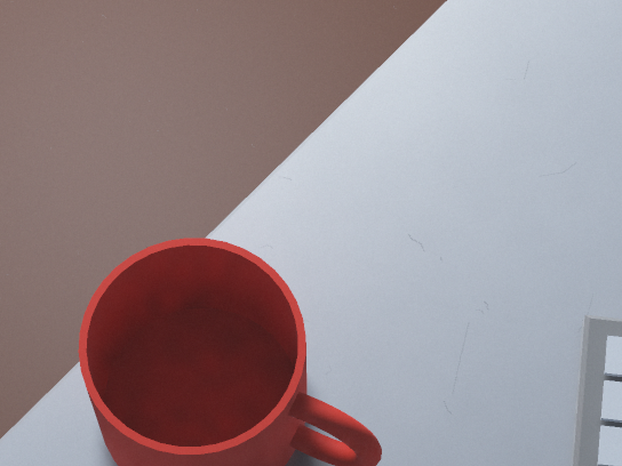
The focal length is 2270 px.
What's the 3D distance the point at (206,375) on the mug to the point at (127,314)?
Roughly 45 mm.

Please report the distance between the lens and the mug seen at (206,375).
Roughly 929 mm.

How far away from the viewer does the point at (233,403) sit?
Roughly 925 mm.

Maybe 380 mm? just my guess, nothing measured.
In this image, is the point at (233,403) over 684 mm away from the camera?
Yes.

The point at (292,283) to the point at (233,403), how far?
Roughly 58 mm.

